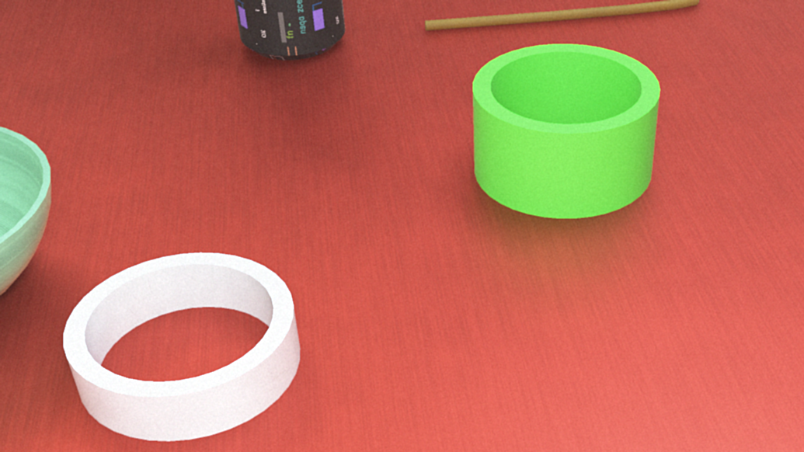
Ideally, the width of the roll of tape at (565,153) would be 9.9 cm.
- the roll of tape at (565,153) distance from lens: 53.2 cm.
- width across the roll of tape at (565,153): 8.9 cm.
